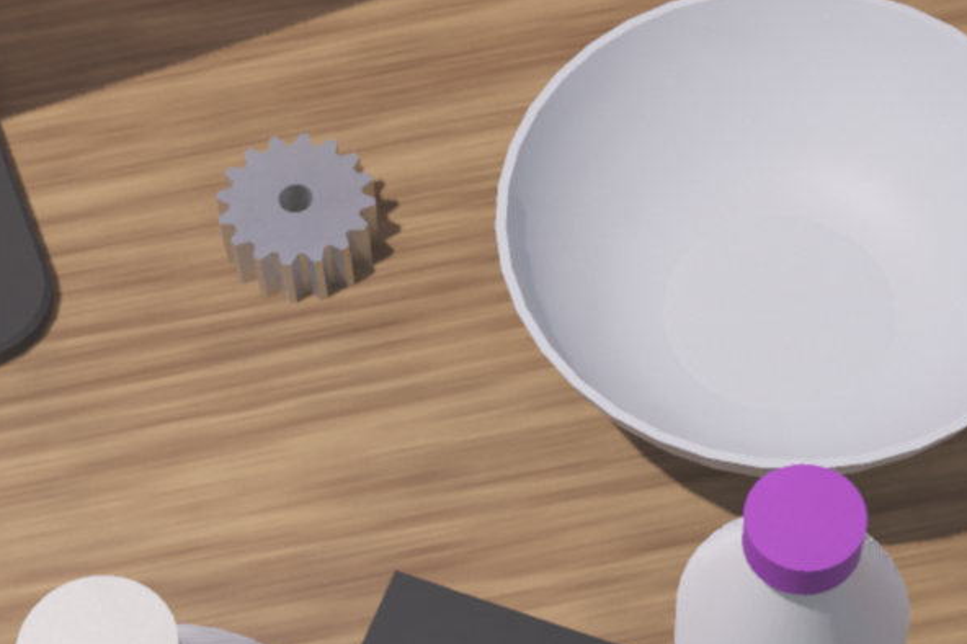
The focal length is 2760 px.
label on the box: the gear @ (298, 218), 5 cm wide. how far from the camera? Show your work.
True size ≈ 5.0 cm (from the question)
Opposite edges: (221, 228), (375, 209)
Apparent size = √((375 - 221)² + (228 - 209)²) = 155 px
Depth = focal length × true size / apparent size = 2760 × 5.0 / 155 = 89.0 cm
